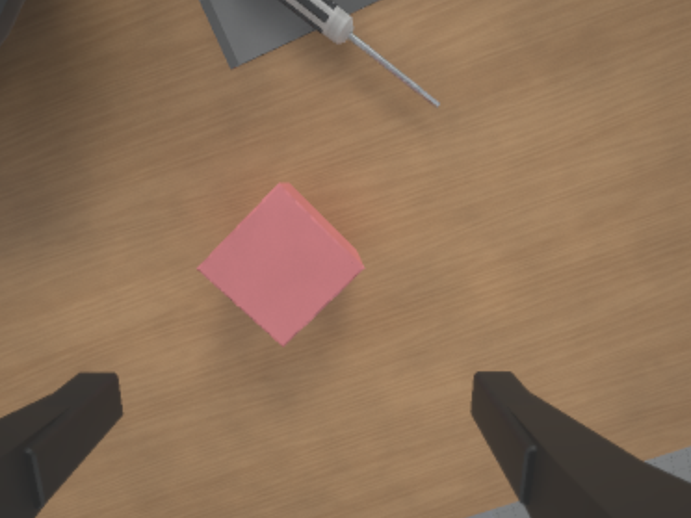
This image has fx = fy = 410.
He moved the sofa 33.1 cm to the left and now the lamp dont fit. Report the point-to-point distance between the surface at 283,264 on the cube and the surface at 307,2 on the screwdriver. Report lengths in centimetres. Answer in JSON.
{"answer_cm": 10.6}
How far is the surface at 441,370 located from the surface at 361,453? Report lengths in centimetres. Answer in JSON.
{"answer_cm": 6.4}
